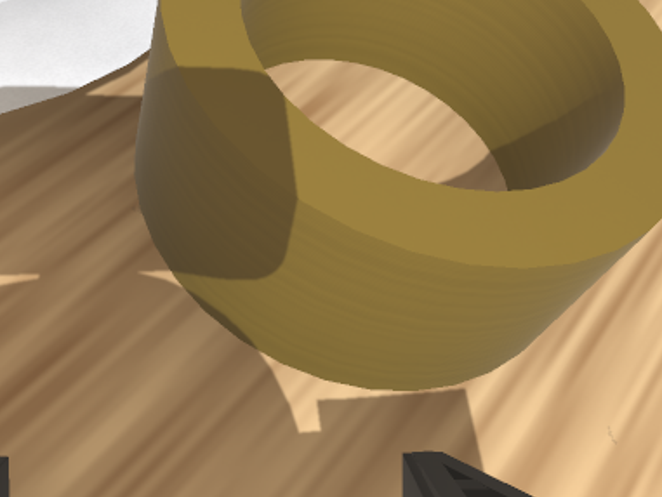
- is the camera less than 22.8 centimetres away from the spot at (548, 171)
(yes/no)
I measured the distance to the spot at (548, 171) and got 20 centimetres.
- yes
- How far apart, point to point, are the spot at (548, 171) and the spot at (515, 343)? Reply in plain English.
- It comes to 4.7 centimetres.
